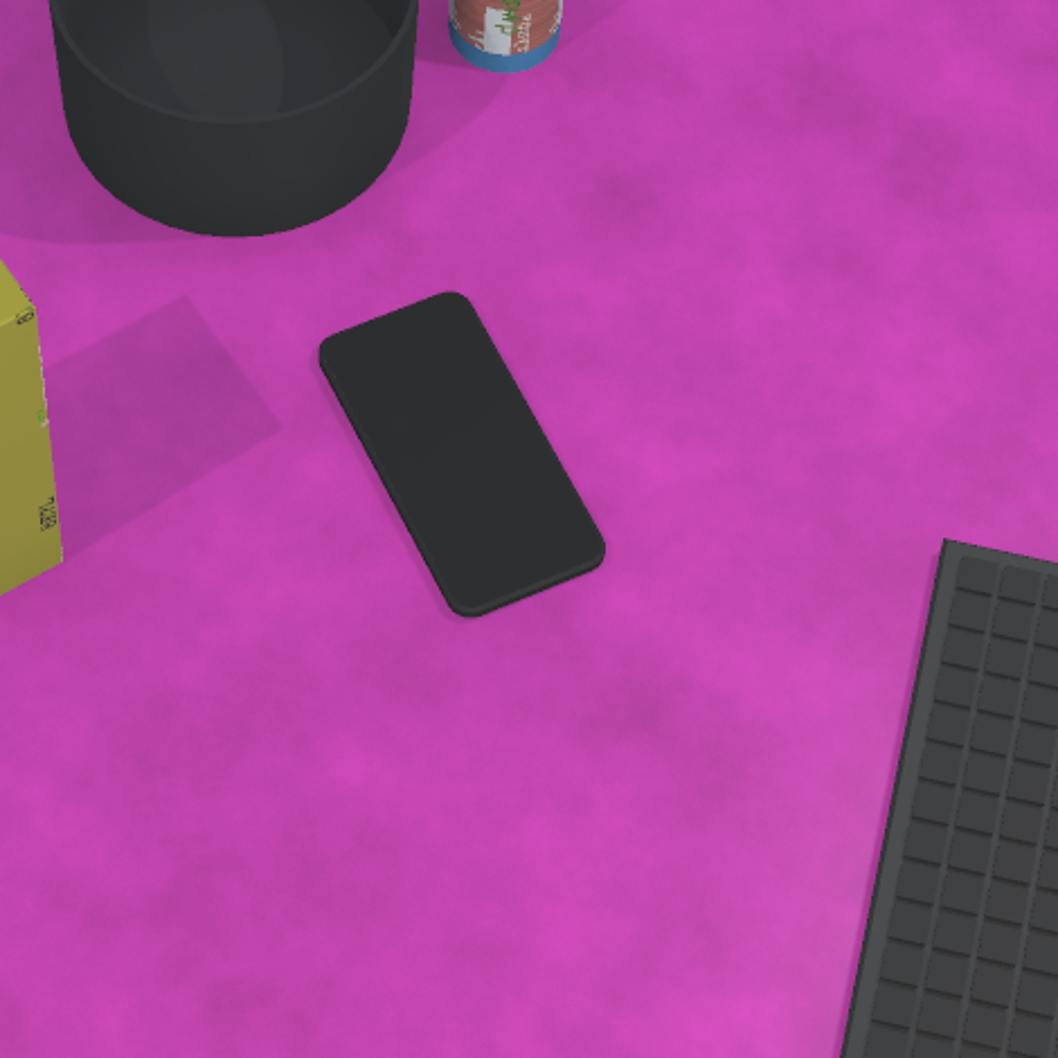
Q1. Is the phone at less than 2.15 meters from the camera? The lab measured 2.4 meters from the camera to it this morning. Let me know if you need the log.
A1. no

